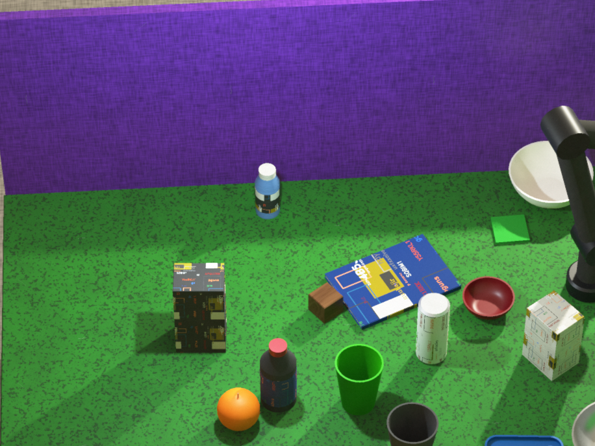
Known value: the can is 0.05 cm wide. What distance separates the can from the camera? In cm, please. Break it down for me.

0.05 cm can't be right, so I'll go by the picture.
Actual size ≈ 5.1 cm
Edges: (417, 327), (447, 329)
Size in pixels = √((447 − 417)² + (329 − 327)²) = 30 px
Focal length ≈ 2530 px
Depth = focal length × actual size ÷ size in pixels = 2530 × 5.1 ÷ 30 = 430.1 cm
